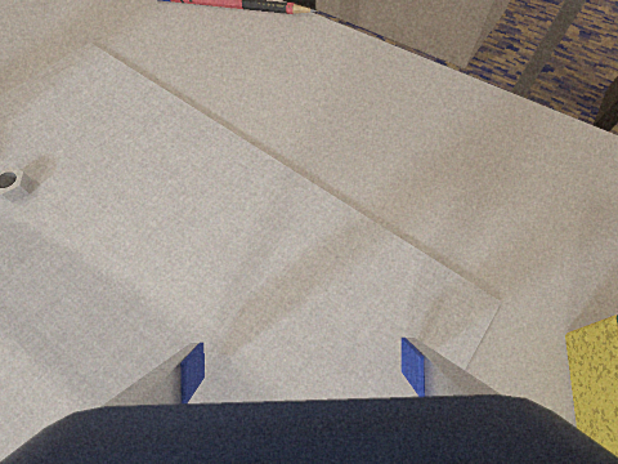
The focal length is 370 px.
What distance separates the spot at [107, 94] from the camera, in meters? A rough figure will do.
about 0.24 meters
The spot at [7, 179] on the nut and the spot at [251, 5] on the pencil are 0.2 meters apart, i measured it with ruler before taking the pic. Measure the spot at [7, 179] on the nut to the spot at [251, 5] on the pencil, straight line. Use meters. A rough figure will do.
0.2 meters
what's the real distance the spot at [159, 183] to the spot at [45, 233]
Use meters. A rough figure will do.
about 0.06 meters
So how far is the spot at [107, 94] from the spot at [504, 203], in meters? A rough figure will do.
about 0.25 meters
